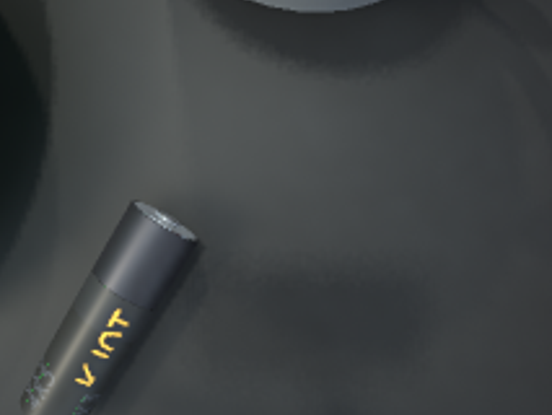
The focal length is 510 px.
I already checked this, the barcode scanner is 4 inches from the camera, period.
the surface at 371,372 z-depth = 6 inches
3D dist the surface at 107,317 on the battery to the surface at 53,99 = 3 inches
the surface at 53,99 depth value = 6 inches
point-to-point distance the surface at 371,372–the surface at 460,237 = 2 inches
